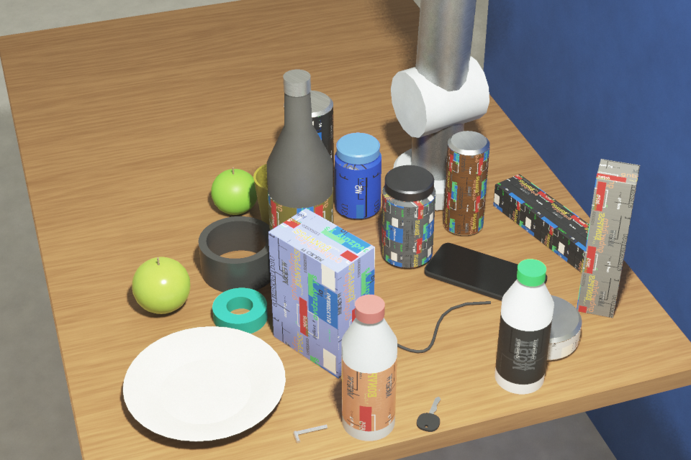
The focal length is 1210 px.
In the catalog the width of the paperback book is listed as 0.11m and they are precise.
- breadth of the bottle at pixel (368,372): 0.06m
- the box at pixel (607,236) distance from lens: 1.39m
